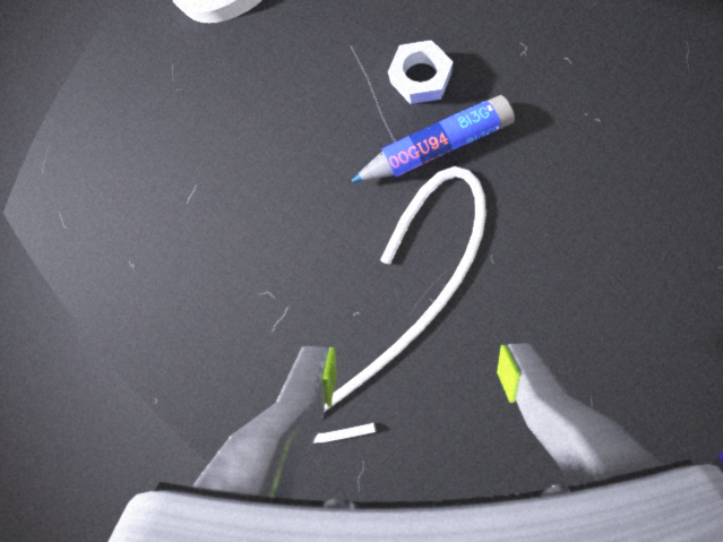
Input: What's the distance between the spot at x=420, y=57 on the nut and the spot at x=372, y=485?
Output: 271 mm.
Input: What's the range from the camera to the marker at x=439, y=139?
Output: 212 mm.
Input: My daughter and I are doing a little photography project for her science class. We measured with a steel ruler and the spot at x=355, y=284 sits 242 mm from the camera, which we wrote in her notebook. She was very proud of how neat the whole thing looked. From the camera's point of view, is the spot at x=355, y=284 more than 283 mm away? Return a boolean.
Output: False
